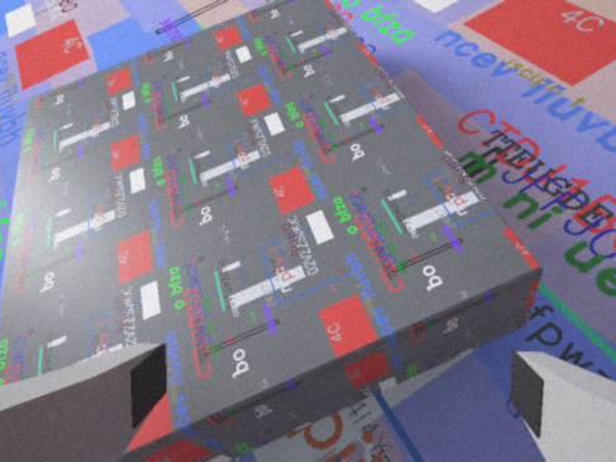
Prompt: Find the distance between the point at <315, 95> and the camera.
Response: 20.4 centimetres

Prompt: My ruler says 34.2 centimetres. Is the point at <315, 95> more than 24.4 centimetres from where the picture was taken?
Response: Yep

